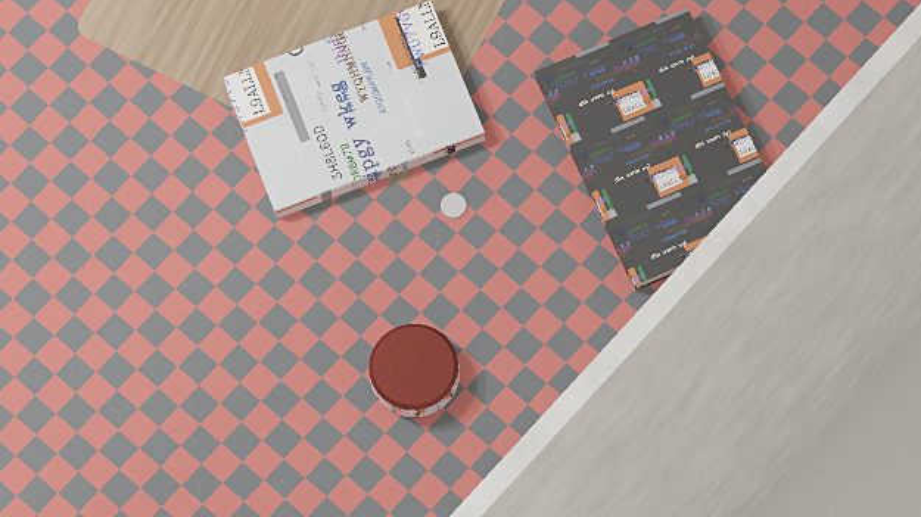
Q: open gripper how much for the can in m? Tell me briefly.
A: I'd put it at 0.09 m.
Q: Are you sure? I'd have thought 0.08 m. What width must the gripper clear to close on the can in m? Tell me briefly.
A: About 0.09 m.
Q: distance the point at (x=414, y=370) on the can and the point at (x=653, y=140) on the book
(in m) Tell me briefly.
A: Roughly 0.33 m in a straight line.
